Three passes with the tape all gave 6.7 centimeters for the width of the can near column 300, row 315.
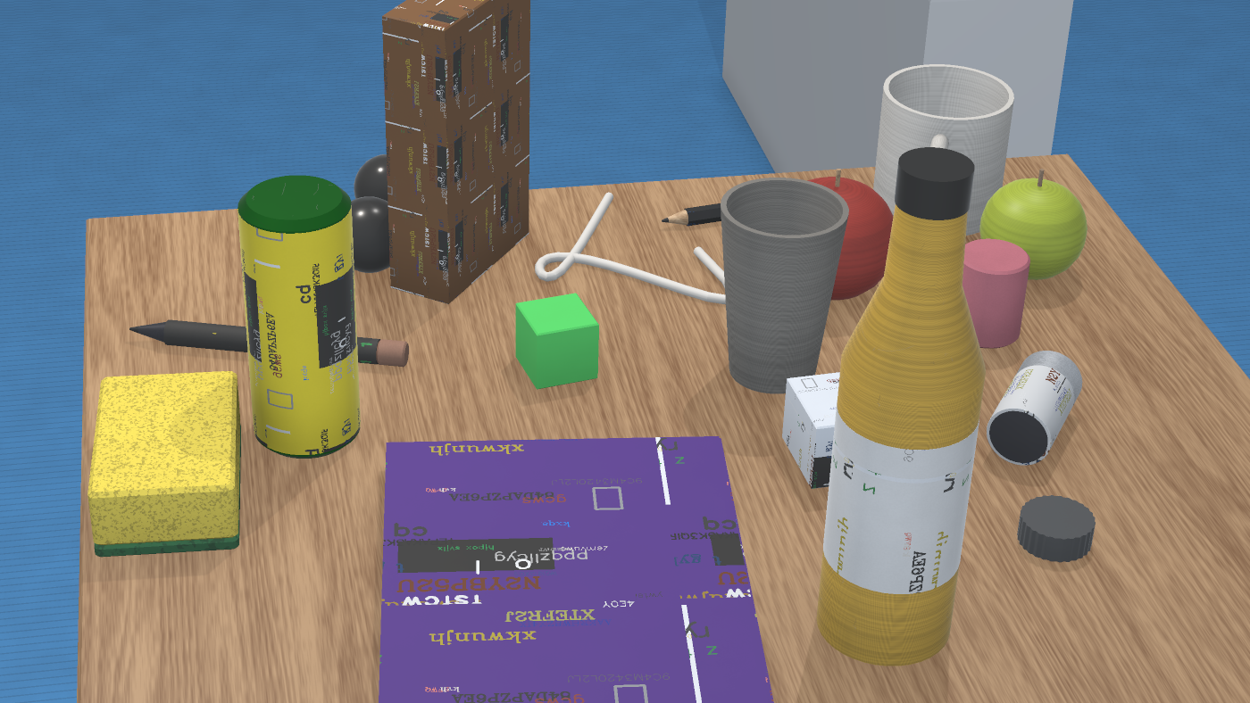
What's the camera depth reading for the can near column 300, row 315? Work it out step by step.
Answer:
Real size = 6.7 cm (your figure)
Edges: (245, 319), (356, 314)
Size in pixels = sqrt((356 - 245)**2 + (319 - 314)**2) = 111 px
Focal length ~ 2200 px
Distance = focal length * real size / size in pixels = 2200 * 6.7 / 111 = 132.8 cm
